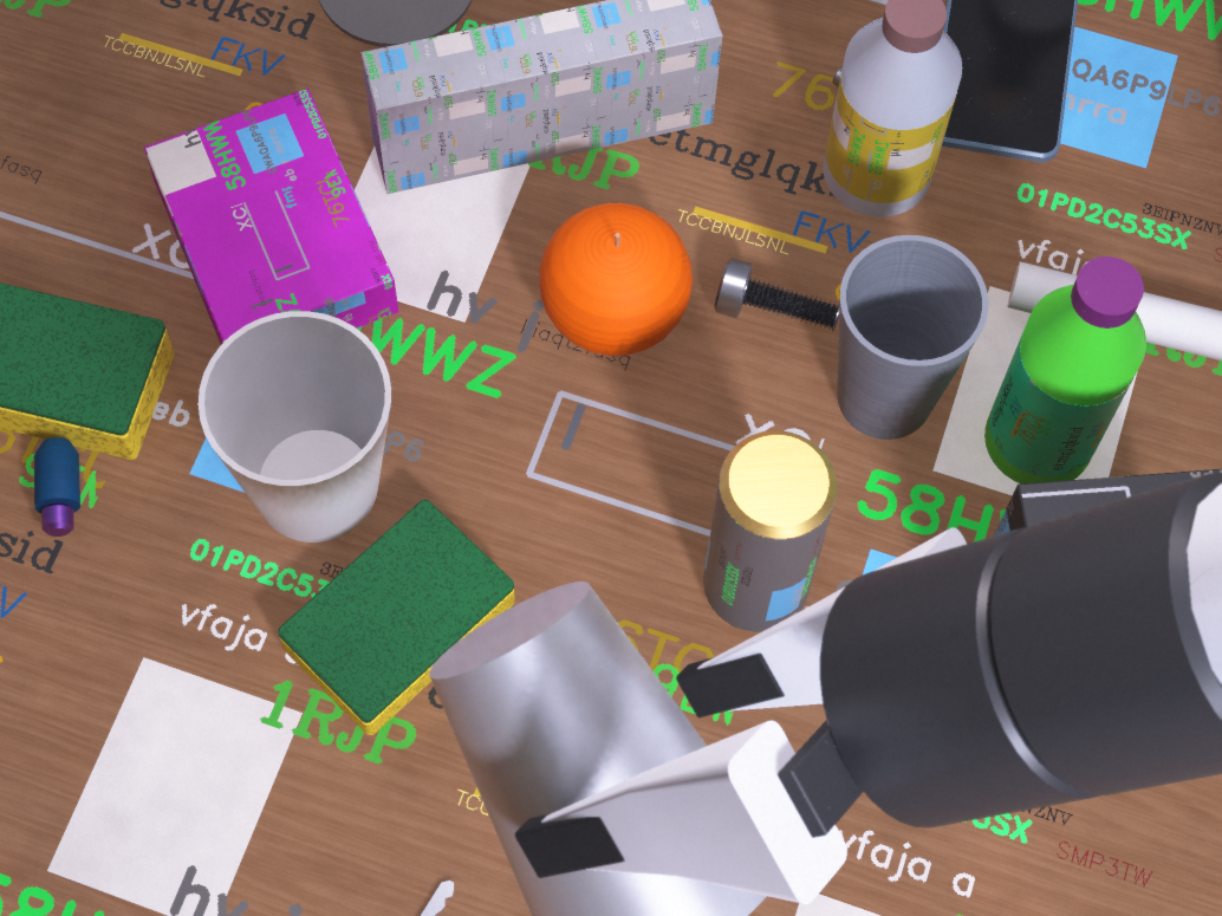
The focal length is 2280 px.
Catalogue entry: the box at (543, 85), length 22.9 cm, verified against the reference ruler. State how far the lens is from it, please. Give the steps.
Real span = 22.9 cm (given)
Opposite edges: (372, 123), (719, 48)
Span in the image = sqrt((719 - 372)^2 + (123 - 48)^2) = 355 px
Depth = focal length * real span / span in the image = 2280 * 22.9 / 355 = 147.1 cm
